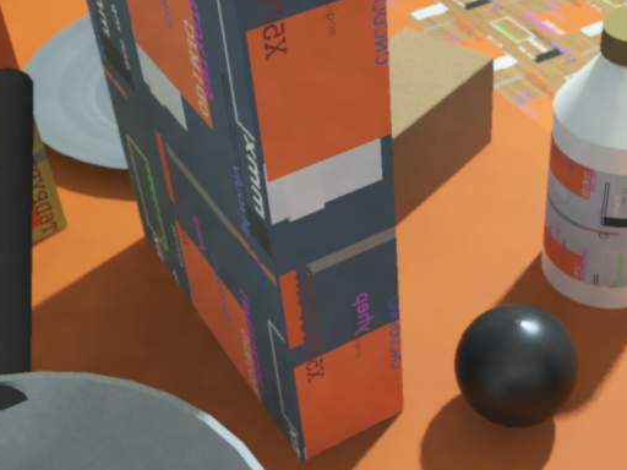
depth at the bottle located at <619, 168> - 19 inches.
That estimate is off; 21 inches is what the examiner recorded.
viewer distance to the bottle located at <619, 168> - 21 inches.
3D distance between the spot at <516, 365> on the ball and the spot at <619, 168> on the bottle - 5 inches.
